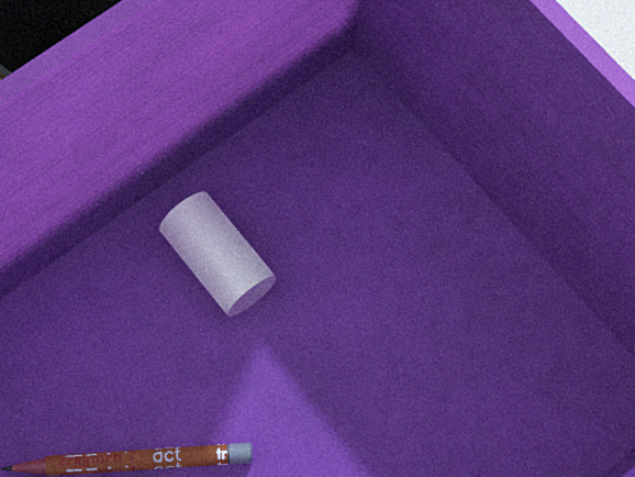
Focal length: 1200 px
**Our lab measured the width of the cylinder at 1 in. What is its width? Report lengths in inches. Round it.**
1 in

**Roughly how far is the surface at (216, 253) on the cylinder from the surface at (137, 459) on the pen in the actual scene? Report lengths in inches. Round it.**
4 in

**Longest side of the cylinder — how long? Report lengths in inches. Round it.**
2 in

